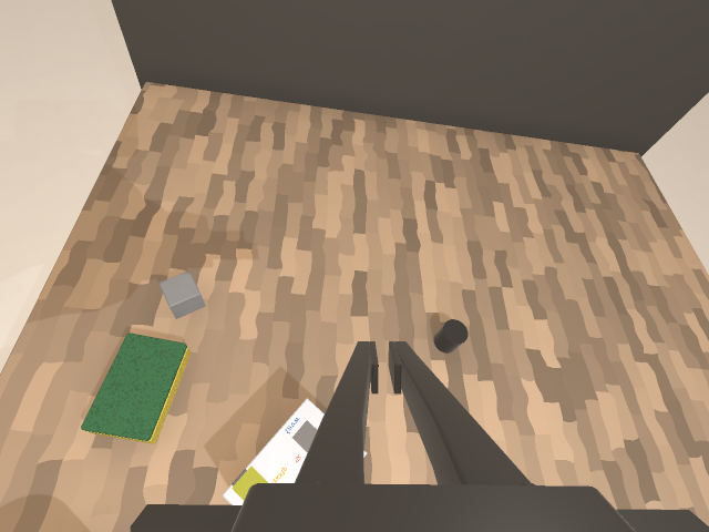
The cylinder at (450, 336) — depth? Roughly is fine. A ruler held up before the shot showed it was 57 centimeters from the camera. The depth is 57 centimeters.
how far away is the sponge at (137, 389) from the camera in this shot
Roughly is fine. That's 47 centimeters.
